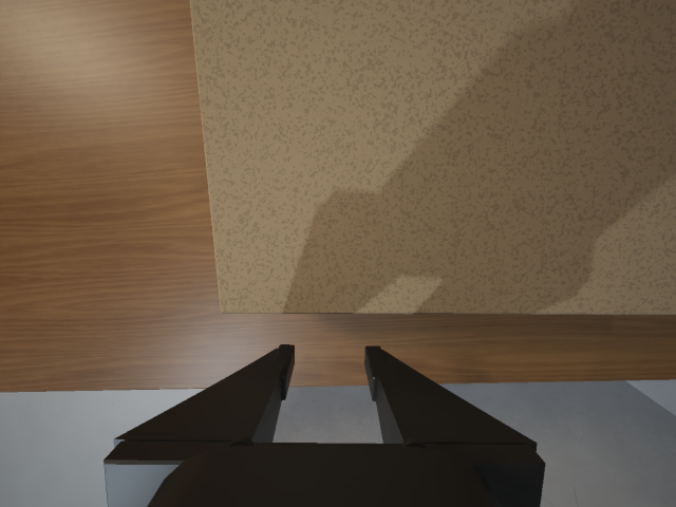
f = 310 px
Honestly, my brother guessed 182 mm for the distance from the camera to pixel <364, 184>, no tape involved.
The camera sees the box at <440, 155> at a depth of 106 mm.
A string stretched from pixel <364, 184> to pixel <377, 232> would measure 18 mm.
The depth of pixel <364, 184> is 110 mm.
